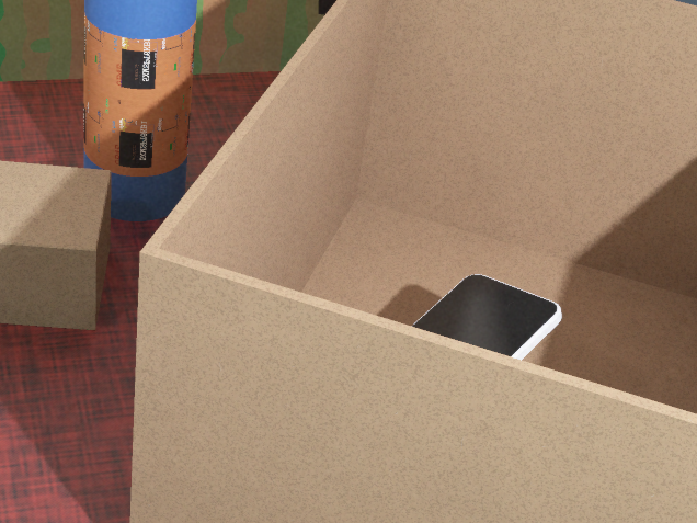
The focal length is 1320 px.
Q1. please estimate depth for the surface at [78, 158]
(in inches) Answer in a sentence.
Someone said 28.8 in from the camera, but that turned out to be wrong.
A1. The surface at [78, 158] has a depth from the camera of 40.2 in.

